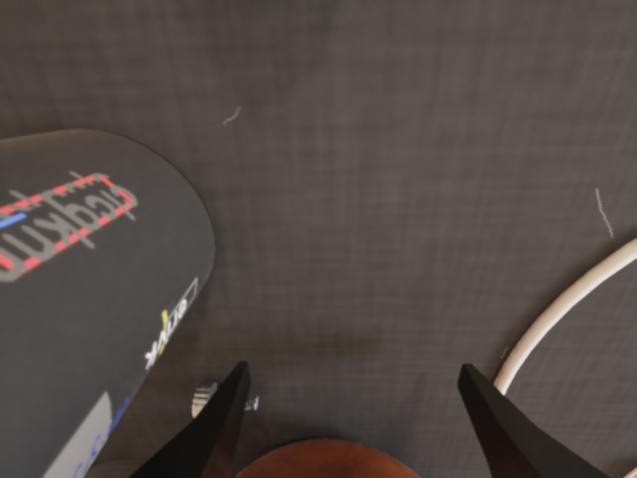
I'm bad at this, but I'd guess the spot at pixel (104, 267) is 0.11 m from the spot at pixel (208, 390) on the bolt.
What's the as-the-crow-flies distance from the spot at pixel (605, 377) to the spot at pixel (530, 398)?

0.03 m.

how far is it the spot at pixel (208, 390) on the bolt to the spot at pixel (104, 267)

0.1 m.

